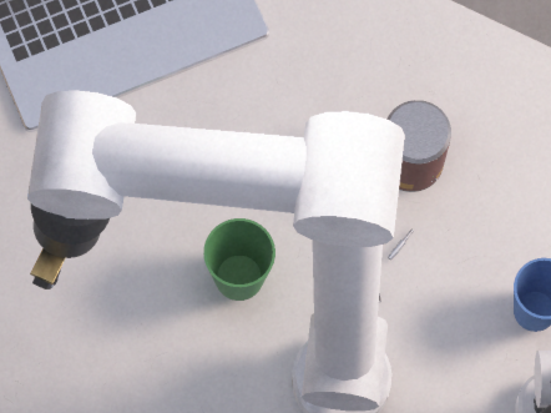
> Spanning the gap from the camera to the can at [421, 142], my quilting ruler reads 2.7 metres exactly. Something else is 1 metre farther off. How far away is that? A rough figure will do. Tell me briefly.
Going by the figure you gave, it's 3.7 metres.
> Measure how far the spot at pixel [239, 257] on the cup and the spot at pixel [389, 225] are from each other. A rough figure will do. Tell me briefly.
I get 0.8 metres.
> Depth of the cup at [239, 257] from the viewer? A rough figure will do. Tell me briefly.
The camera is 2.8 metres from the cup at [239, 257].
